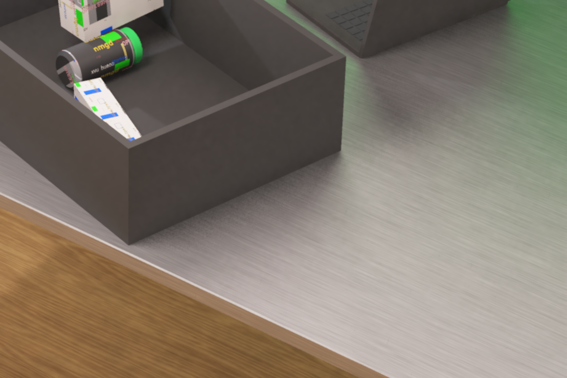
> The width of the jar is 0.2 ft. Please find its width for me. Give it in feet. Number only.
0.2
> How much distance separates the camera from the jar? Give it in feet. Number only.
13.9
